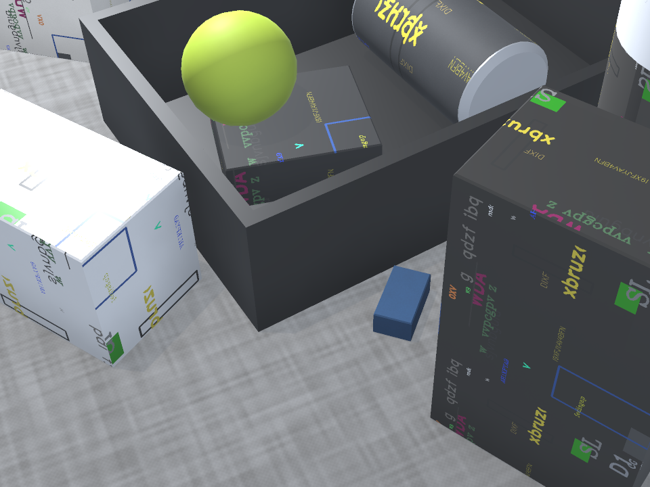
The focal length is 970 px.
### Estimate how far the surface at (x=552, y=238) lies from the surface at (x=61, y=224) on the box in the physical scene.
225 millimetres

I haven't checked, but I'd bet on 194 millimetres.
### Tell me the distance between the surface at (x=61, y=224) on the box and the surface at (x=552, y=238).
225 millimetres

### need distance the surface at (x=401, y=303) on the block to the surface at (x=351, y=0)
253 millimetres

